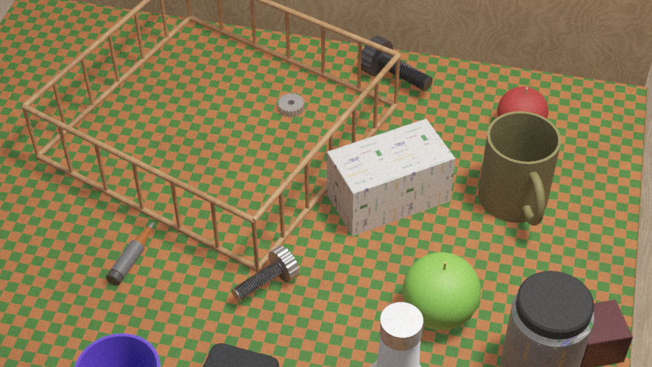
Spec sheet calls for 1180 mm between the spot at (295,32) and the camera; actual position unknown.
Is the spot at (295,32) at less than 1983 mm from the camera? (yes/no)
Yes
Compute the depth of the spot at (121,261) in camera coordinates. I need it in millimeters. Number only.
1173
